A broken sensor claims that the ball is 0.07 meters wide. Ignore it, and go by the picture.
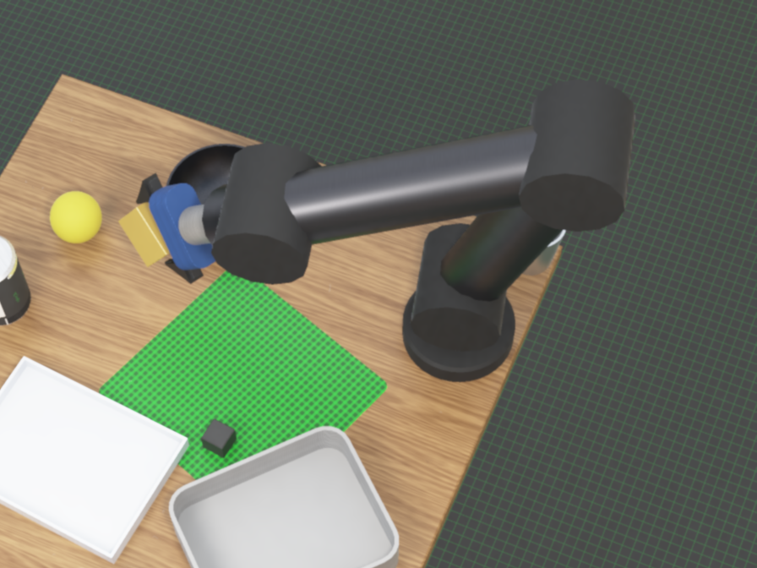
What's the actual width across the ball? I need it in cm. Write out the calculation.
Depth ~ 215.0 cm
Edges: (57, 199), (94, 235)
Size in pixels = sqrt((94 - 57)**2 + (235 - 199)**2) = 52 px
Focal length ~ 1690 px
Physical size = depth * size in pixels / focal length = 215.0 * 52 / 1690 = 6.6 cm
